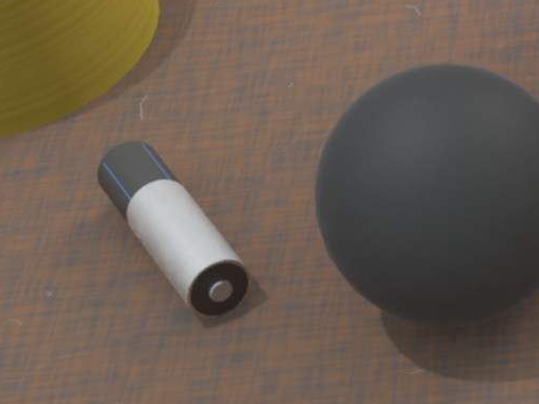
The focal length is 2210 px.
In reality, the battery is 1.8 centimeters wide.
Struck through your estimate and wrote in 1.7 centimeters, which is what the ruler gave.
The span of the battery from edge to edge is 1.7 centimeters.
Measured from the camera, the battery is 57.2 centimeters away.
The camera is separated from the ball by 51 centimeters.
